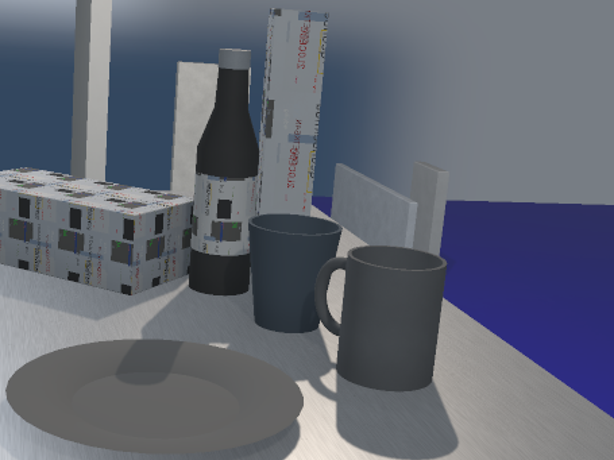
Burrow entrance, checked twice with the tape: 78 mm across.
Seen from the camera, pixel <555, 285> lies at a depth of 4226 mm.
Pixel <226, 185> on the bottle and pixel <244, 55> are 121 mm apart.
